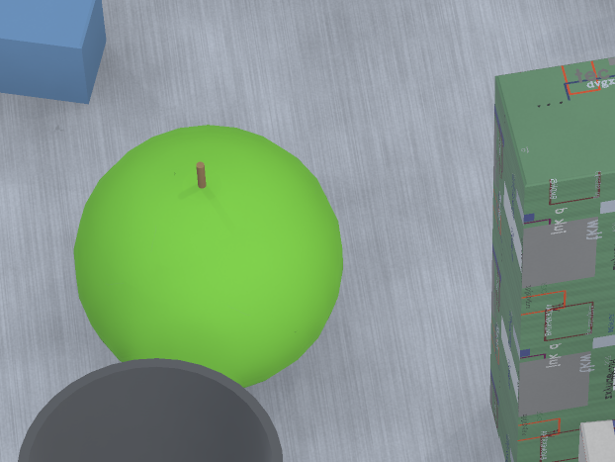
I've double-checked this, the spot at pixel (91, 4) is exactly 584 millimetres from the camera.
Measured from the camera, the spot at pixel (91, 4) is 584 millimetres away.
